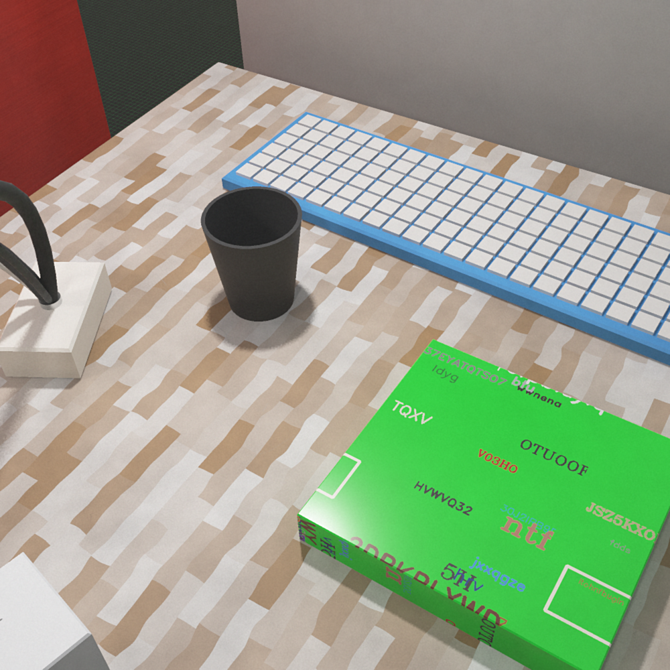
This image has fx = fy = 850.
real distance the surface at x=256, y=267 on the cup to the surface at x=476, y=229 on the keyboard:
19.7 cm.
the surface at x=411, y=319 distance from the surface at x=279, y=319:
9.9 cm.
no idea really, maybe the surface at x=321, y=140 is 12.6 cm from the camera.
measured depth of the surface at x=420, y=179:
74.3 cm.
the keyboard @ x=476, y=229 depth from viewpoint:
69.1 cm.
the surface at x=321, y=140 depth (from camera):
79.2 cm.
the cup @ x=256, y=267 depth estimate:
59.9 cm.
